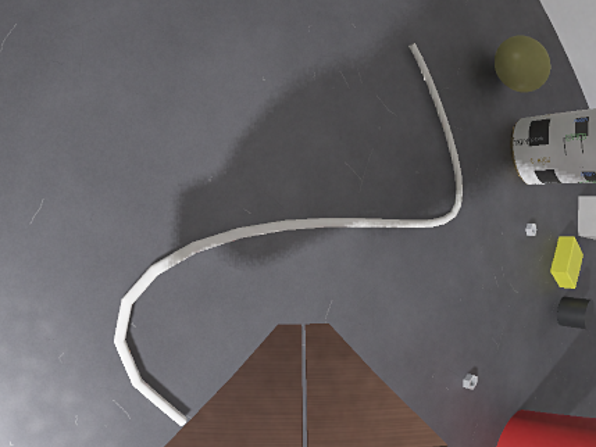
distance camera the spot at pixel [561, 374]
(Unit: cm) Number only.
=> 37.9
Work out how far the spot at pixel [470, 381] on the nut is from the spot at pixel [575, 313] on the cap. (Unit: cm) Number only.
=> 16.3
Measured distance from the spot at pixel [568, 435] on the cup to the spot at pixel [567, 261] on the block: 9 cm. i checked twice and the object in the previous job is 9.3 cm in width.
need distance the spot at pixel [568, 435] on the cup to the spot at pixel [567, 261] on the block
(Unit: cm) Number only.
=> 9
